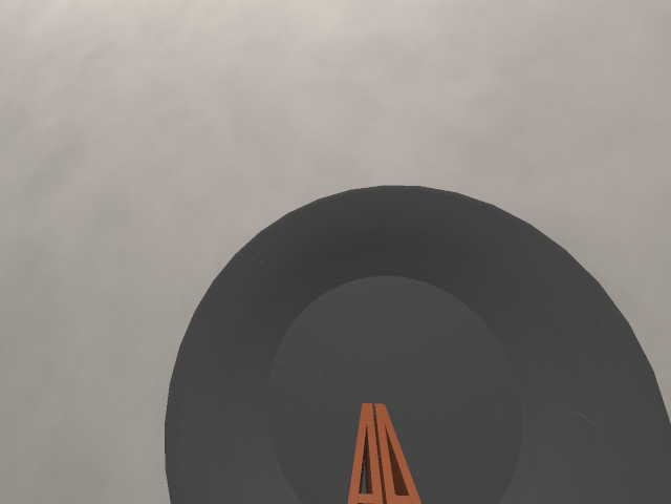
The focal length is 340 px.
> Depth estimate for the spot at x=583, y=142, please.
approx. 19.9 centimeters
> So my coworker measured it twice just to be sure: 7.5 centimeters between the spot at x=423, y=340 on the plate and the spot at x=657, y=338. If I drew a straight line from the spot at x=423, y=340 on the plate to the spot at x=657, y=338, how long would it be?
7.5 centimeters
